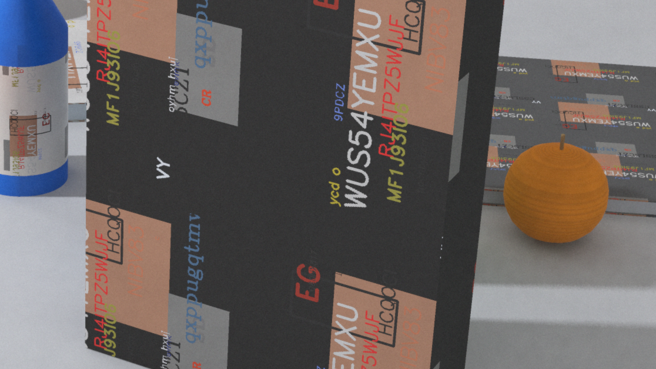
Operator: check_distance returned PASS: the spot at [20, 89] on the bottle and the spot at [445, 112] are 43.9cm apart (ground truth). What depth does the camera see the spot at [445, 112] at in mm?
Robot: 1080 mm
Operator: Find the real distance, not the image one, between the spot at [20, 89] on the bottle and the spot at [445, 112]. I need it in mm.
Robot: 439 mm
